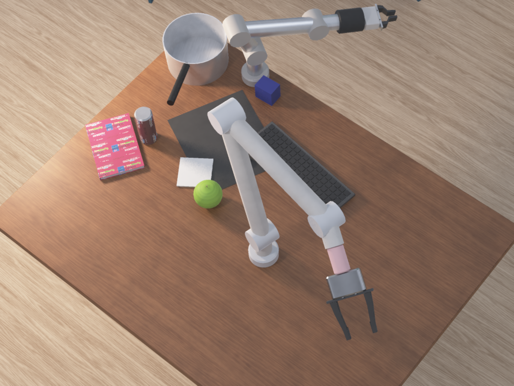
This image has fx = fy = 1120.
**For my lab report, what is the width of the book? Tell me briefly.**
Looks like 0.4ft.

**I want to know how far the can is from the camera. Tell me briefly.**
10.9ft.

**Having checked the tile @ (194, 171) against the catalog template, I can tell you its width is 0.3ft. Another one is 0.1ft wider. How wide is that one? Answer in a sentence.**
It works out to 0.4ft.

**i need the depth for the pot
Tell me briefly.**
Depth: 11ft.

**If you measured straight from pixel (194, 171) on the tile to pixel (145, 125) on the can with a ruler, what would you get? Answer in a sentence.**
It comes to 0.6ft.

